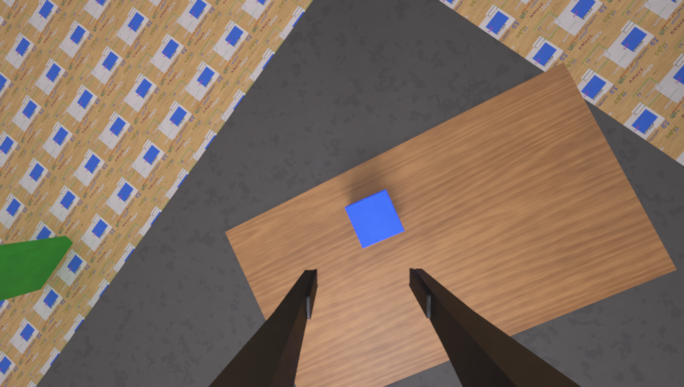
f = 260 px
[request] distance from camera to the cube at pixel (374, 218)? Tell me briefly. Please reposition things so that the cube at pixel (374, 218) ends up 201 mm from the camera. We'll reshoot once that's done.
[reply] It's roughly 215 mm from the lens.
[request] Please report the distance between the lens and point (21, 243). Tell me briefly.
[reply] That's 1173 mm.
